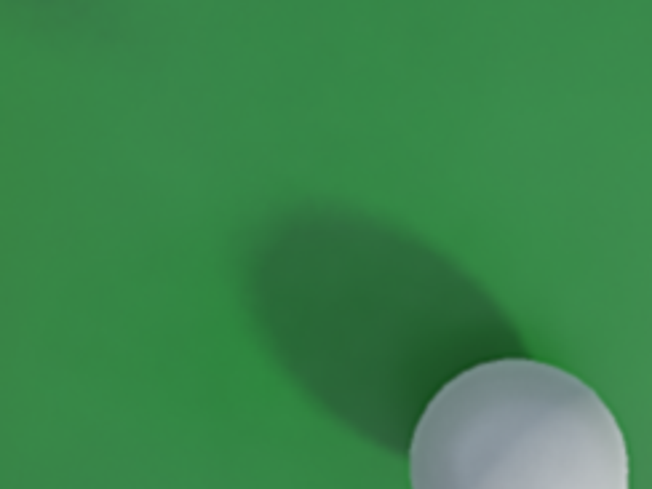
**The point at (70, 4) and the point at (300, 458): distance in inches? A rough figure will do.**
Close to 3 inches.

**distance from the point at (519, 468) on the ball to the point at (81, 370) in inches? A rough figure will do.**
My estimate is 3 inches.

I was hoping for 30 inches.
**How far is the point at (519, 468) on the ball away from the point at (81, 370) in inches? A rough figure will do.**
About 3 inches, straight-line.

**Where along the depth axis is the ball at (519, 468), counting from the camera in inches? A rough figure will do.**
Maybe 6 inches.

